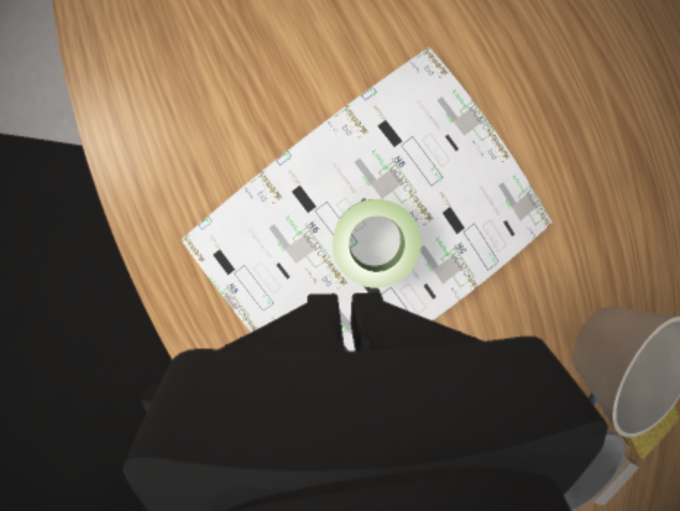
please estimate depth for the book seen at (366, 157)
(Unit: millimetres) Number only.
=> 210
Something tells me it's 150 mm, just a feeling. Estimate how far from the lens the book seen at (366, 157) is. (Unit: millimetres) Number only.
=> 210
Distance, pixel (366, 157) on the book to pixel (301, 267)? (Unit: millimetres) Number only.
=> 79
